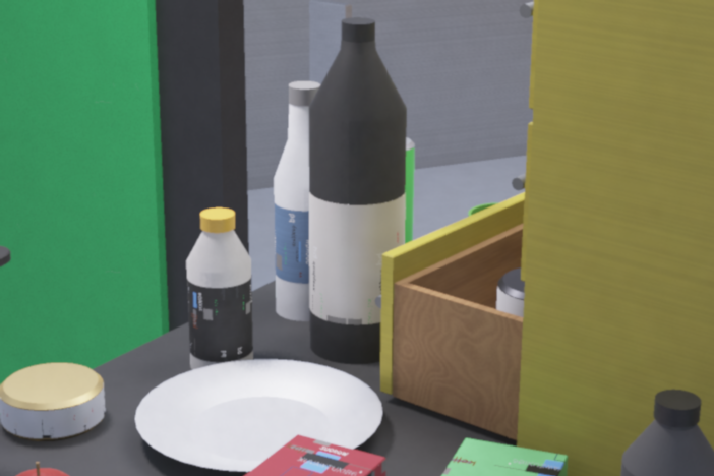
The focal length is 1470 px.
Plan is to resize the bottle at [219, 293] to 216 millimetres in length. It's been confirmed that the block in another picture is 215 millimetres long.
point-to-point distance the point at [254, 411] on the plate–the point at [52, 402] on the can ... 169 millimetres
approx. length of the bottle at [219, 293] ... 138 millimetres
